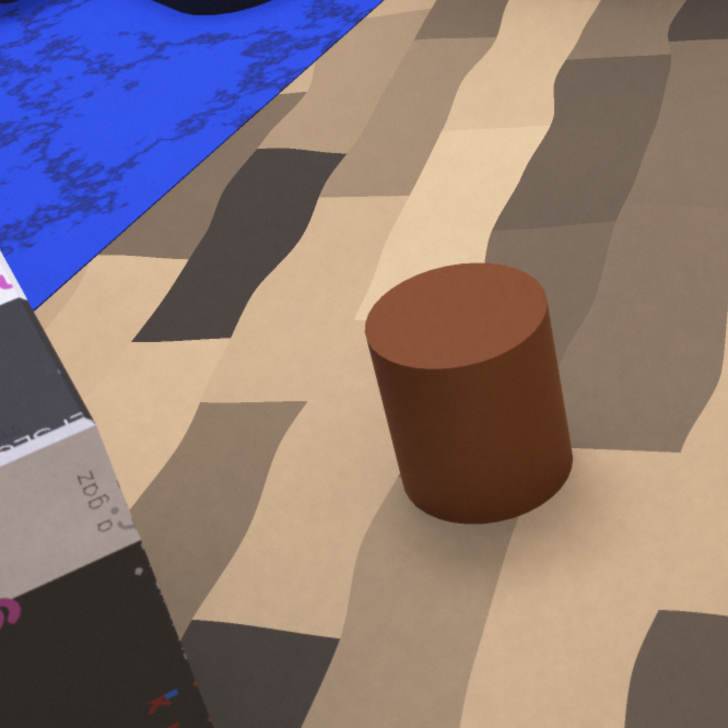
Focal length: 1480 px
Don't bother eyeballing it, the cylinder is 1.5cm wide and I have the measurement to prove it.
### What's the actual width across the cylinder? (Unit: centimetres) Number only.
1.5

